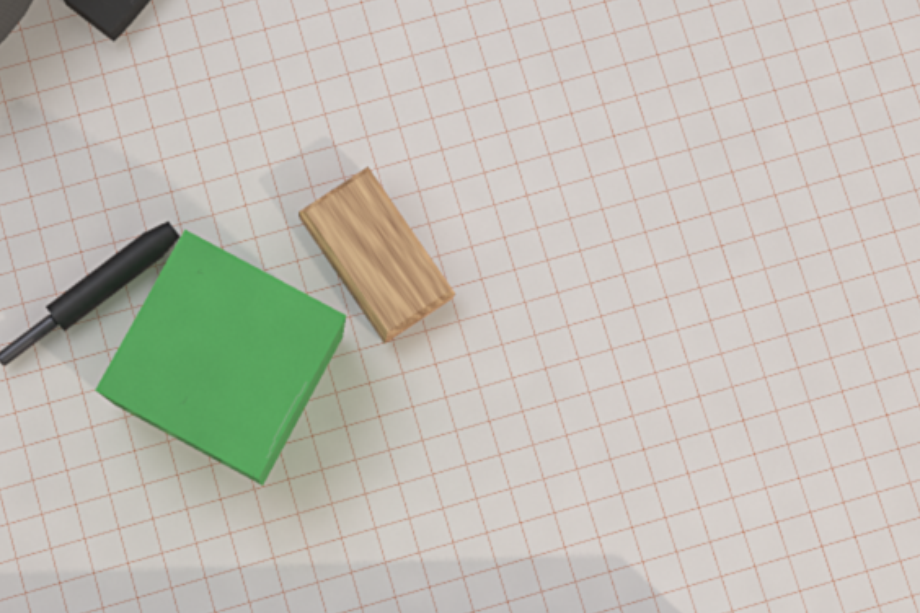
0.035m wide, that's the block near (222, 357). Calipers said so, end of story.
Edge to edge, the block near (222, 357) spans 0.035m.
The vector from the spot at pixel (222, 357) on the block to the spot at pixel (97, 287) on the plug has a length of 0.042m.
